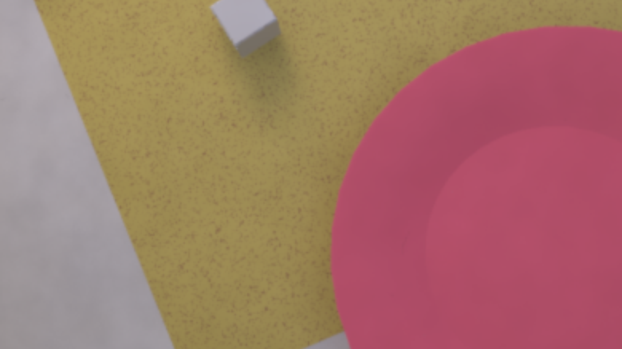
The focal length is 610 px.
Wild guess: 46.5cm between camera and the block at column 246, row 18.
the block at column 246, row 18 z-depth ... 33.4cm
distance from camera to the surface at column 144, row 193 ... 35.8cm
